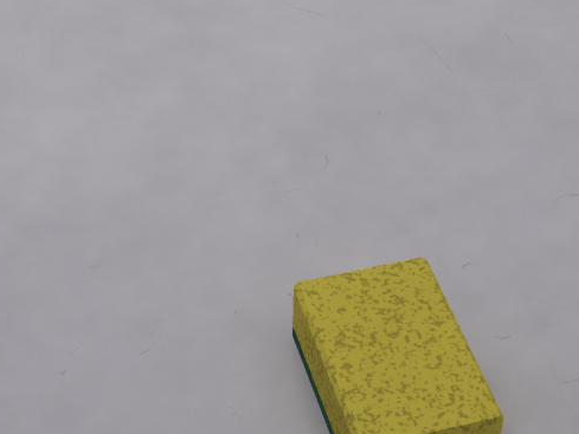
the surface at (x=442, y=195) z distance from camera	26.9in
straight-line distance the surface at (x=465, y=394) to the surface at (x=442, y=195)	6.1in
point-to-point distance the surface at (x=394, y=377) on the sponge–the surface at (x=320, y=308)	1.9in
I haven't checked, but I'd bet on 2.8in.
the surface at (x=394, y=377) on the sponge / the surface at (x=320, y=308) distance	1.9in
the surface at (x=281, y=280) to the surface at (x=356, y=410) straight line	4.4in
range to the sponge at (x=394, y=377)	22in
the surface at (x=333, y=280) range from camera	23.4in
